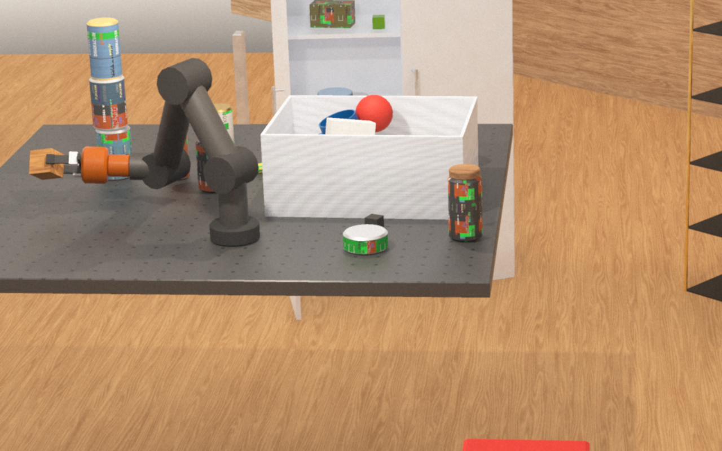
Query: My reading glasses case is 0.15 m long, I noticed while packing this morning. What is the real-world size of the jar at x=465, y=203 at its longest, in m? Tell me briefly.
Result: I'd put the jar at x=465, y=203 at 0.15 m.
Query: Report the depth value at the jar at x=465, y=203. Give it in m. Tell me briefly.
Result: Estimated at 3.52 m.
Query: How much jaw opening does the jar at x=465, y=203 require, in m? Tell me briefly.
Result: The jar at x=465, y=203: about 0.06 m.
